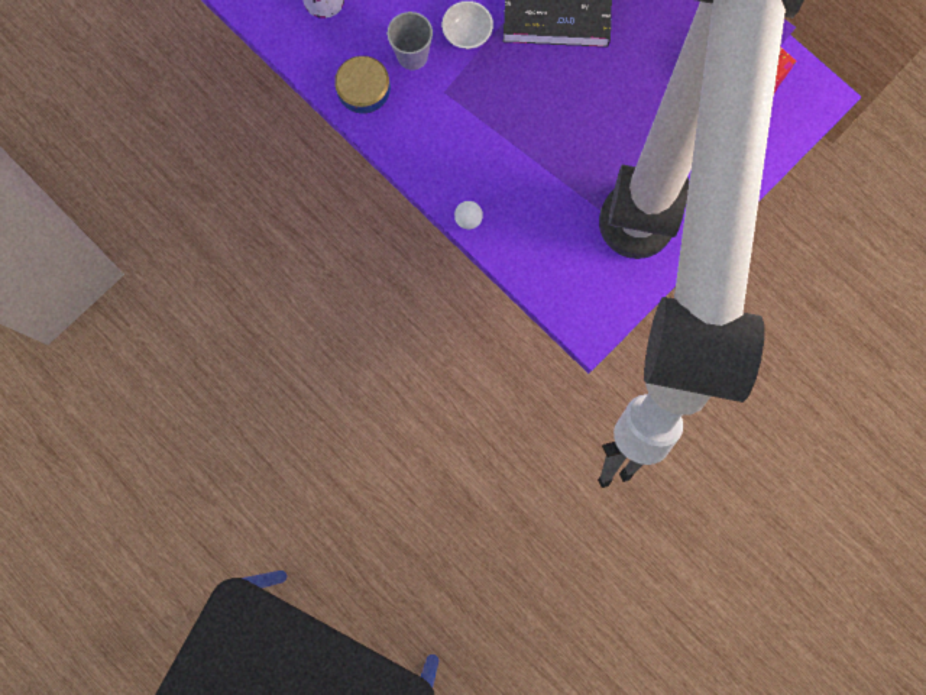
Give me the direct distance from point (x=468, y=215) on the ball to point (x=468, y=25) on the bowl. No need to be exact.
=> Straight line: 33 cm.
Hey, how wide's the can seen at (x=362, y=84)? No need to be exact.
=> My estimate is 8 cm.
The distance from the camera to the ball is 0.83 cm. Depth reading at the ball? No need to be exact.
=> 0.83 cm can't be right. It looks like about 153 cm.
